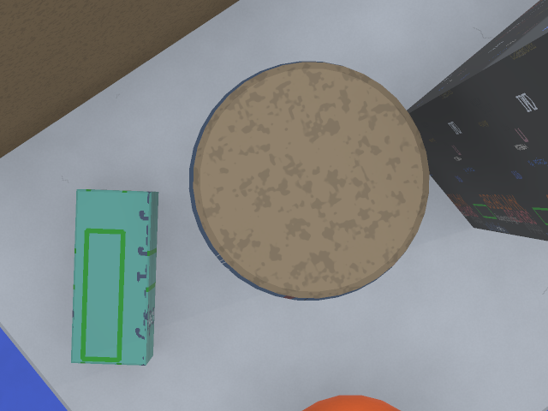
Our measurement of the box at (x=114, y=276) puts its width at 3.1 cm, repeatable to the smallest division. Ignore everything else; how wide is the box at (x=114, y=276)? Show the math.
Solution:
True span: about 3.1 cm (as stated)
There's nothing to calculate: the width is 3.1 cm.
